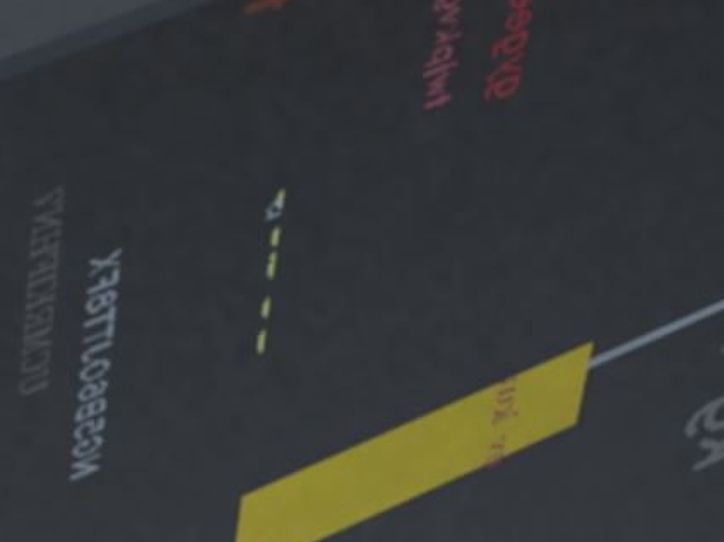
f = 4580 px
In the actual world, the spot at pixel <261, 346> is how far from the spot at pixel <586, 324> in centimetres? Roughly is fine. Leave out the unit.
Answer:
3
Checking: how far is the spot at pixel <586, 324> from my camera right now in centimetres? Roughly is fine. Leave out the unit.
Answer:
32
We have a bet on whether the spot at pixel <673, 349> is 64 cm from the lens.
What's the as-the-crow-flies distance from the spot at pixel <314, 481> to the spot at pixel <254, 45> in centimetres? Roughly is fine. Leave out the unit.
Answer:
5
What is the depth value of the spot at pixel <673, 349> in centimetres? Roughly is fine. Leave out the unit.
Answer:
33
